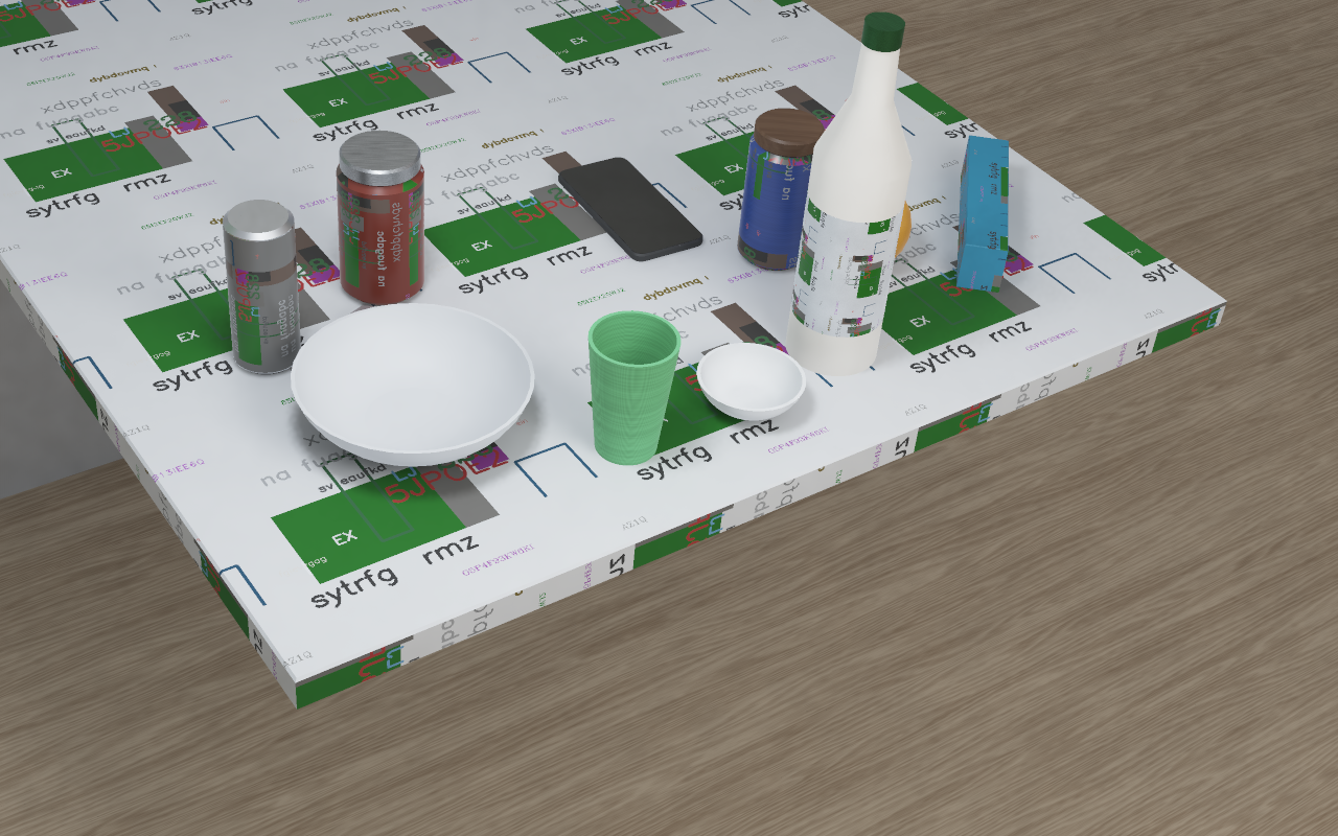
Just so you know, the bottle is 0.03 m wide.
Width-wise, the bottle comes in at 0.03 m.
